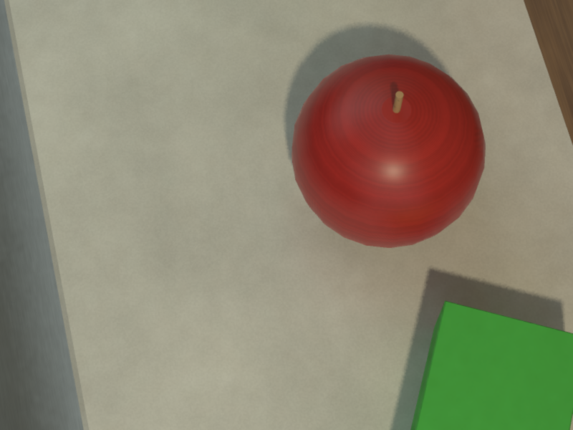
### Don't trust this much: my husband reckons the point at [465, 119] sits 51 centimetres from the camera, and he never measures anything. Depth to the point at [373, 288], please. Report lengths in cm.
45.4 centimetres

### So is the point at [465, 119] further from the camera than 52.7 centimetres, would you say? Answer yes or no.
no

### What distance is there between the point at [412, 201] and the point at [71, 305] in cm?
12.9 centimetres

